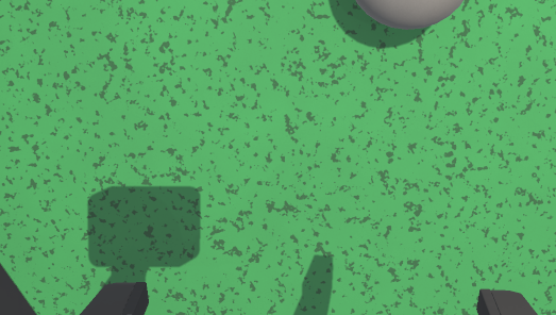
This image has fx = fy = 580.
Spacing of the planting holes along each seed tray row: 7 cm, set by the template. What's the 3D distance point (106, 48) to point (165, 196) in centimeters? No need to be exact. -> About 8 cm
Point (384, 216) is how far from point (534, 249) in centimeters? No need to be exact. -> About 8 cm
